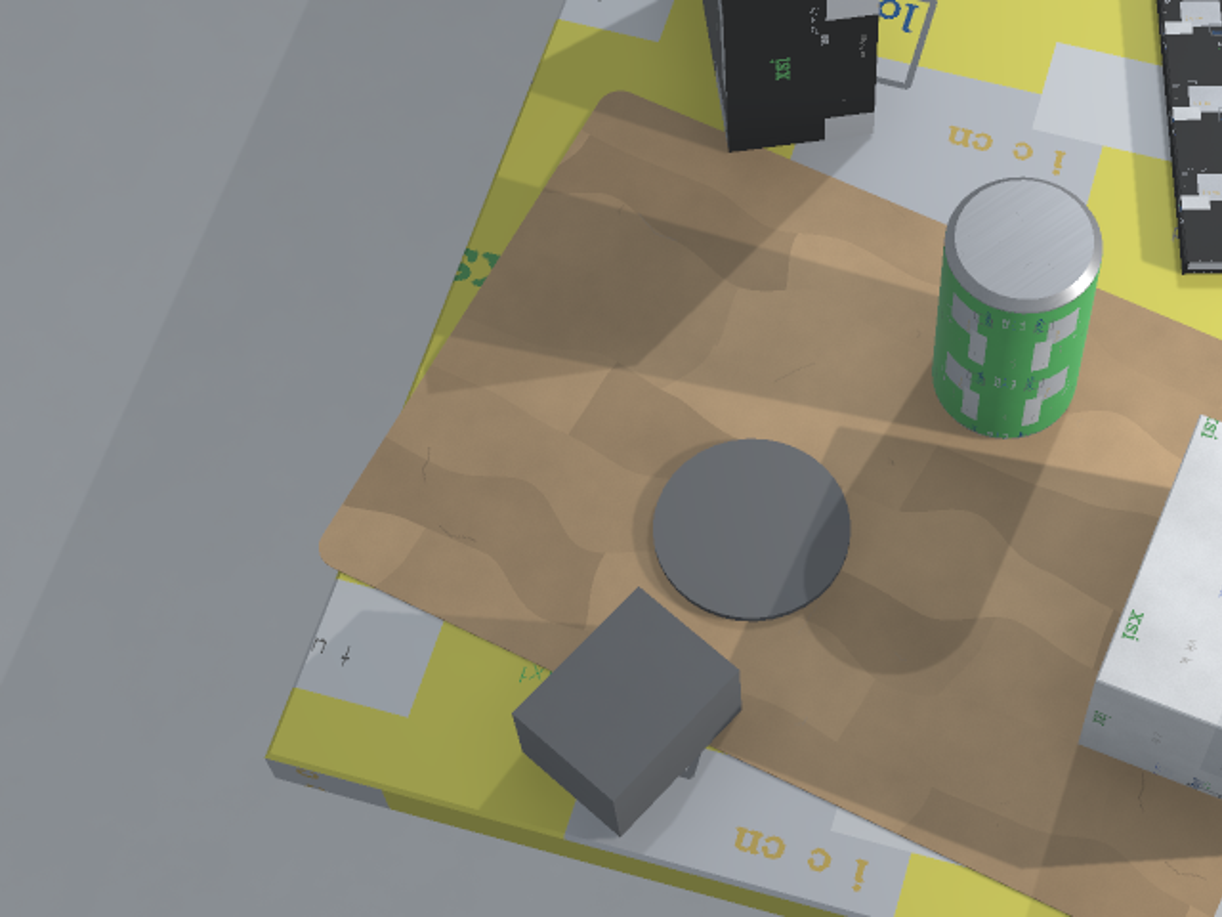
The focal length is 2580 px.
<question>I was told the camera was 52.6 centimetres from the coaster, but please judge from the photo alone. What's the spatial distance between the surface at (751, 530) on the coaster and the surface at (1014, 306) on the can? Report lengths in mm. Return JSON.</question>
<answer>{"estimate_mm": 166}</answer>
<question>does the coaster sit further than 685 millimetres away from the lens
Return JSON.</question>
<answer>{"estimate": true}</answer>
